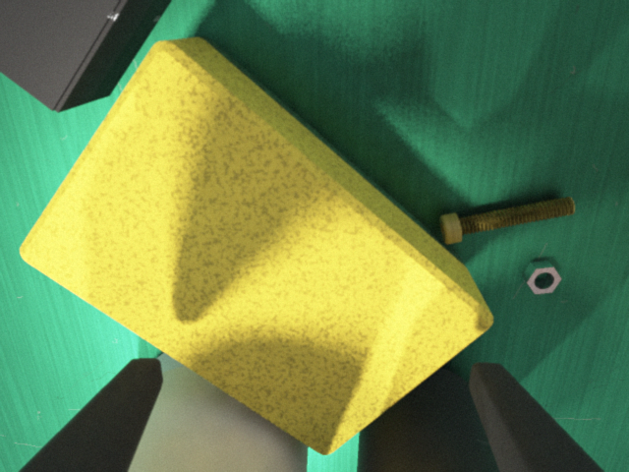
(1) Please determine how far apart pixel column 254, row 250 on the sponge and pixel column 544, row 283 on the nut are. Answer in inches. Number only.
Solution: 4
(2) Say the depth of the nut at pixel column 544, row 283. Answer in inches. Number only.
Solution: 6.3
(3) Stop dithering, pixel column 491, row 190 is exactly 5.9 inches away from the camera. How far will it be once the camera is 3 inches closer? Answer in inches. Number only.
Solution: 2.9
